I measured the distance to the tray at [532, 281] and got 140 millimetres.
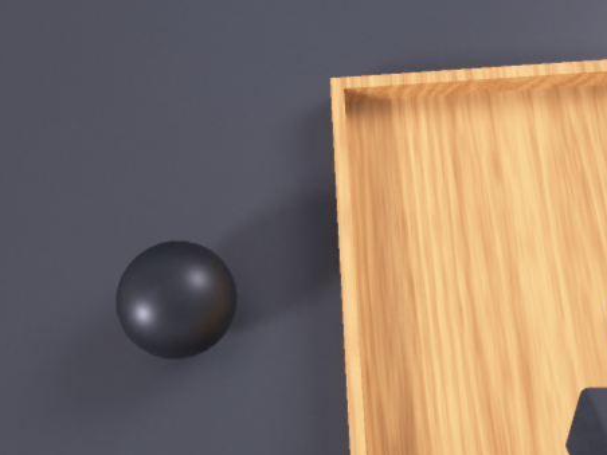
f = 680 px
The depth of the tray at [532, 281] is 140 millimetres.
